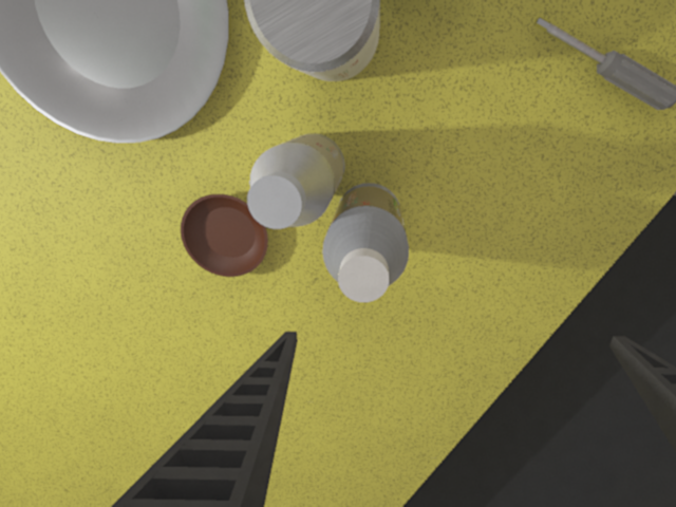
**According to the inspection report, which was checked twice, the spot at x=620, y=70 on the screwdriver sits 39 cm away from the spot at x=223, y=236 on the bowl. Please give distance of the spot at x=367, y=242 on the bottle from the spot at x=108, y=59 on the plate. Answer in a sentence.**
I get 29.3 cm.

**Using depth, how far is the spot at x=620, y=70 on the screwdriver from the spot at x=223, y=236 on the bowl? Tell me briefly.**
According to the information above, 39 cm.

